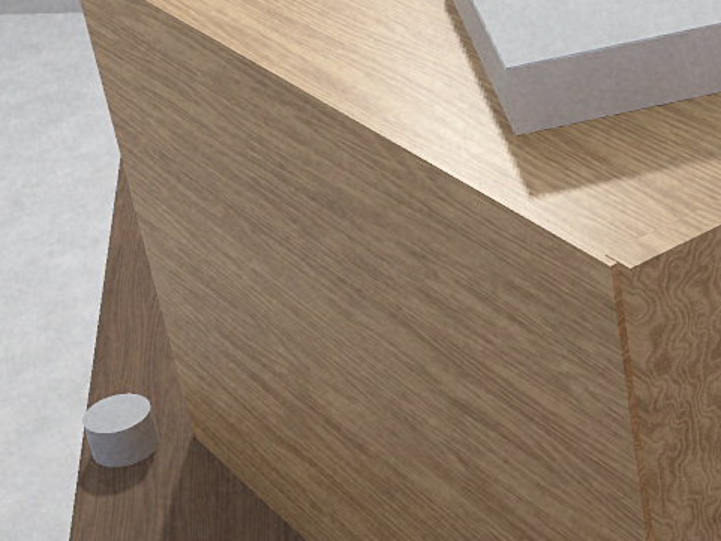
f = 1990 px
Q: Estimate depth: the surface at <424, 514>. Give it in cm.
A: Its depth is about 98.4 cm.
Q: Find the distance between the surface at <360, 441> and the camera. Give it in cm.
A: Approximately 102.2 cm.
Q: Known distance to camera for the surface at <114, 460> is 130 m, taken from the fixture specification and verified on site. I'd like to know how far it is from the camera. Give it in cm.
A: About 126.8 cm, going by the photo. Is 130 m a typo?
